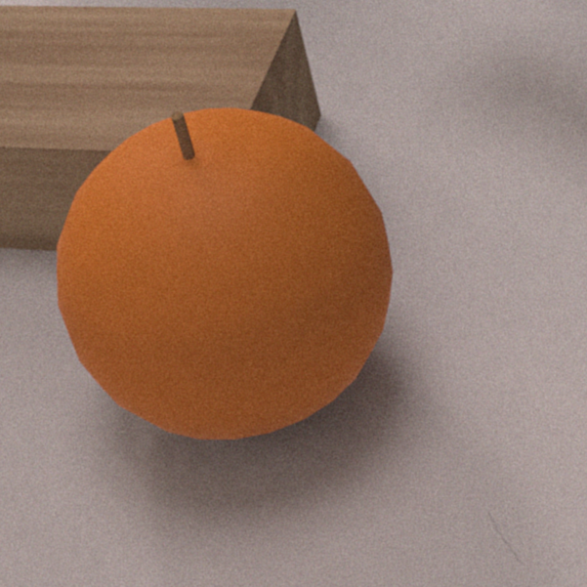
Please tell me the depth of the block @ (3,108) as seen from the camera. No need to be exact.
51 centimeters
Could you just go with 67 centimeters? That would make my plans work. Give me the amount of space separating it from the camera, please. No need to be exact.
51 centimeters
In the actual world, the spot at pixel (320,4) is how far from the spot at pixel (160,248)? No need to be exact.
17 centimeters
